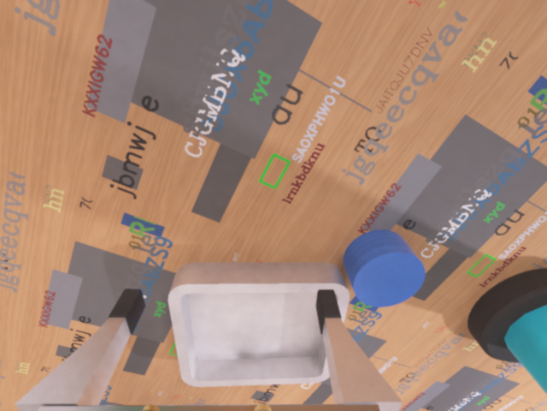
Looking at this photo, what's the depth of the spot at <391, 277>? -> Roughly 18.7 centimeters
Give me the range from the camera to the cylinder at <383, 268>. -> Roughly 18.3 centimeters
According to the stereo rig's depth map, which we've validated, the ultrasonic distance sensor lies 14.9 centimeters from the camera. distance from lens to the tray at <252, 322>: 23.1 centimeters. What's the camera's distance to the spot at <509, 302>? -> Roughly 21.7 centimeters
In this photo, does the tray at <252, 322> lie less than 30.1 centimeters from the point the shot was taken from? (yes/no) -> Yes
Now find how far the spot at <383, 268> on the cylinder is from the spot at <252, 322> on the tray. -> Roughly 11.2 centimeters
